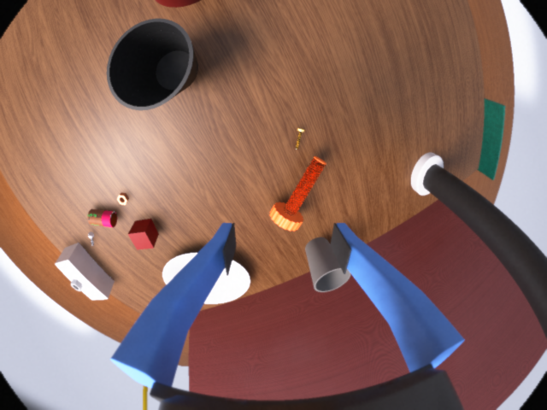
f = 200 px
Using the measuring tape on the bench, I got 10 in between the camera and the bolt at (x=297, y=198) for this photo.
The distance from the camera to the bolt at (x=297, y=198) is 10 in.
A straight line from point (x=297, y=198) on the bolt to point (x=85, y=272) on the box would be 17 in long.
